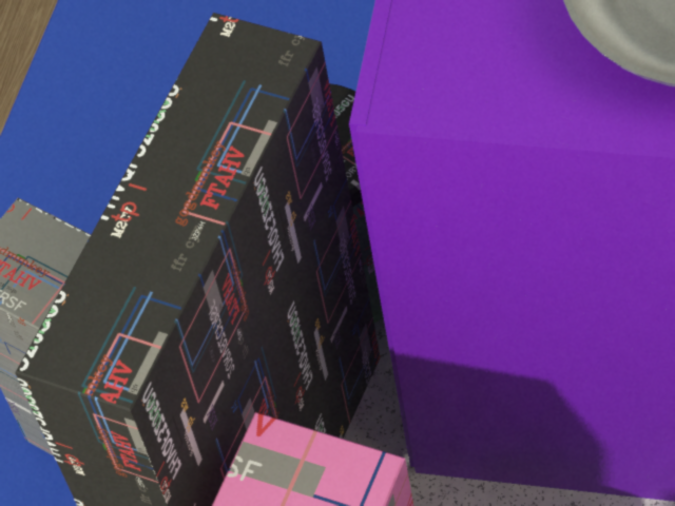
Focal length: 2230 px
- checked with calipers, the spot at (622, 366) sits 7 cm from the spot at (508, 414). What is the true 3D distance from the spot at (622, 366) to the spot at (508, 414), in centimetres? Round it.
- The straight-line distance between the spot at (622, 366) and the spot at (508, 414) is 7 cm.
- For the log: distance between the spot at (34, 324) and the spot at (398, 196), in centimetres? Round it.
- The segment joining the spot at (34, 324) and the spot at (398, 196) has a length of 17 cm.
